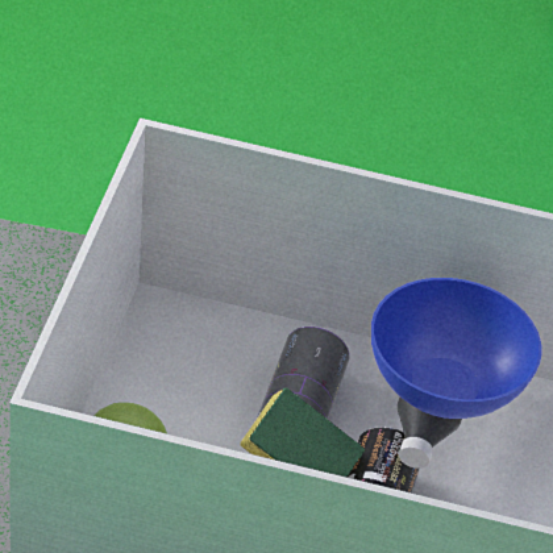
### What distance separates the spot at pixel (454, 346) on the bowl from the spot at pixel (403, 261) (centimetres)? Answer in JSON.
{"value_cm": 13}

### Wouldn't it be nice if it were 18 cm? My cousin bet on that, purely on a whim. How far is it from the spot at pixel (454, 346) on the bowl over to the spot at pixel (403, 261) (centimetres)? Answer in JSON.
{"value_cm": 13}

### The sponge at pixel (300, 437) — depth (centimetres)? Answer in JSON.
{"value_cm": 298}

